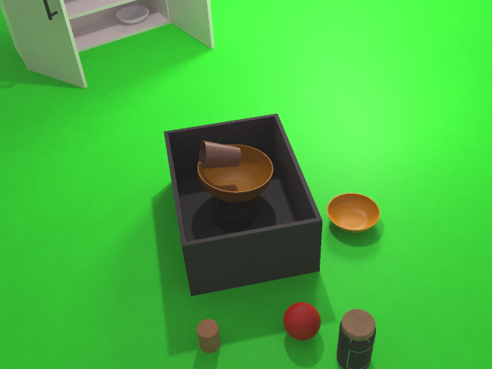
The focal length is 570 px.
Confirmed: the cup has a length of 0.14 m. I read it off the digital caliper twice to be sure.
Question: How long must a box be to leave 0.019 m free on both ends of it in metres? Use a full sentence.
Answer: Going by the figure you gave, it's 0.178 m.

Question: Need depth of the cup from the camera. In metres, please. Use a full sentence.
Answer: The depth of the cup is 1.801 m.

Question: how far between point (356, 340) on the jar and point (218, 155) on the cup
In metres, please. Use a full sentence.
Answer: The segment joining point (356, 340) on the jar and point (218, 155) on the cup has a length of 0.725 m.

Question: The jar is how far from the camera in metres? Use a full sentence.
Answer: The jar sits 1.375 m from the camera.

